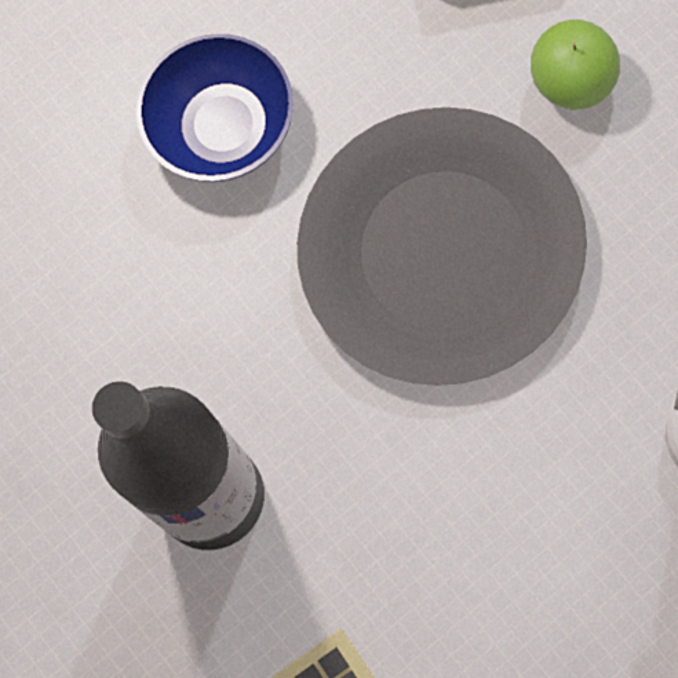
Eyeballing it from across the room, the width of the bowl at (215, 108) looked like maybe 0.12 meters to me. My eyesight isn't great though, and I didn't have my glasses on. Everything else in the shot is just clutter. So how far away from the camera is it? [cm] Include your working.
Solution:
Physical span ≈ 11.4 cm
Edges: (160, 161), (269, 52)
Span in the image = √((269 - 160)² + (161 - 52)²) = 154 px
Focal length ≈ 2110 px
Distance from the camera = focal length · physical span / span in the image = 2110 · 11.4 / 154 = 156.2 cm
